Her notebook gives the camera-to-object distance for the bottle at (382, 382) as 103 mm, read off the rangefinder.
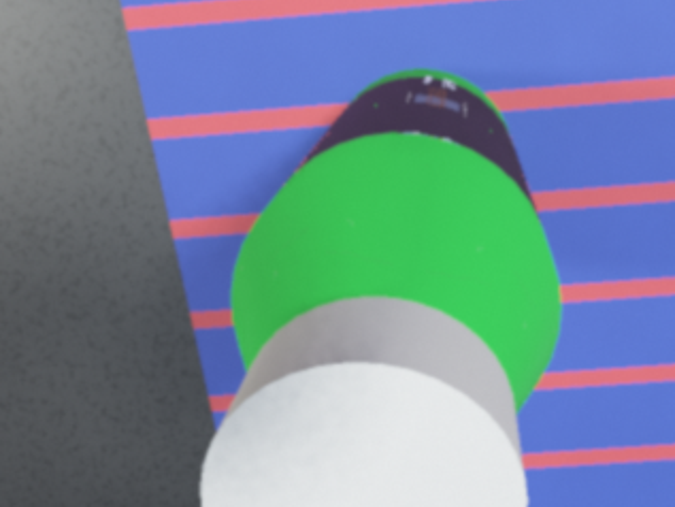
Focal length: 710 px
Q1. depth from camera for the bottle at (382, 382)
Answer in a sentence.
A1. The z-distance from the camera to the bottle at (382, 382) is 103 mm.

